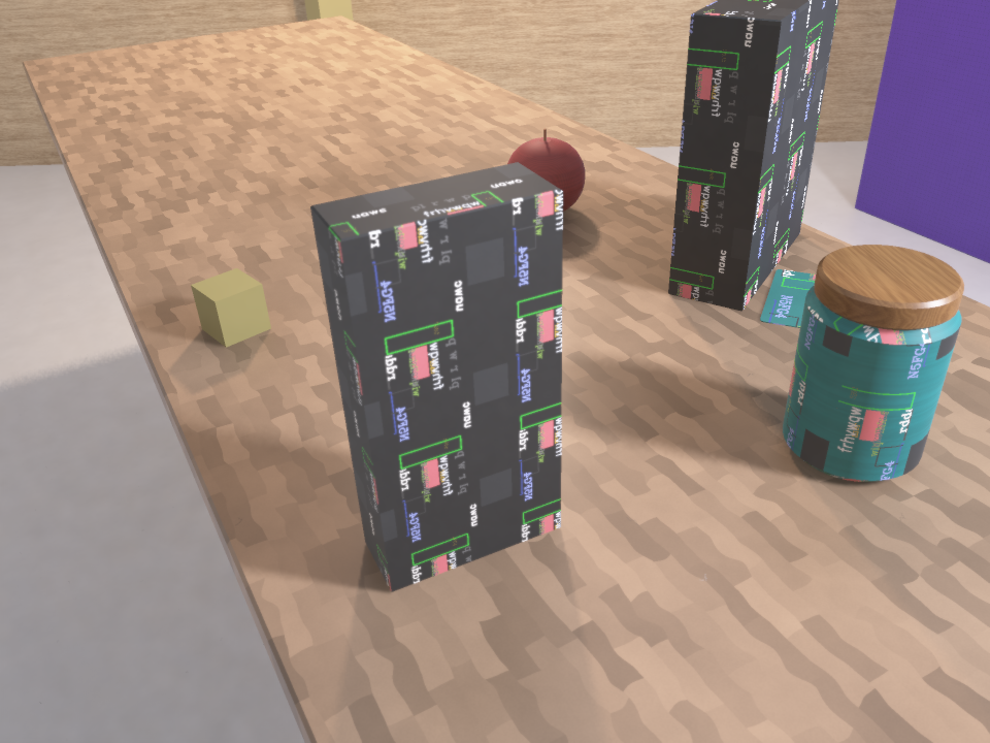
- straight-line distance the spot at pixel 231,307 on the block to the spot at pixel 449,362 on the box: 293 mm
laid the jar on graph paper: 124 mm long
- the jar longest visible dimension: 124 mm
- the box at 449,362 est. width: 98 mm
